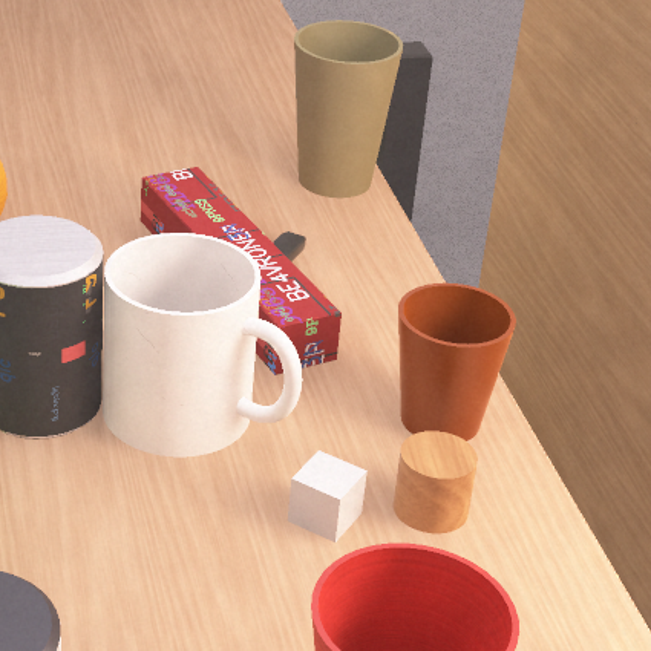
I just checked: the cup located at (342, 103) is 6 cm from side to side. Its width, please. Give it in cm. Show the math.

Physical size = 6.0 cm (from the question)
So the width is 6.0 cm.
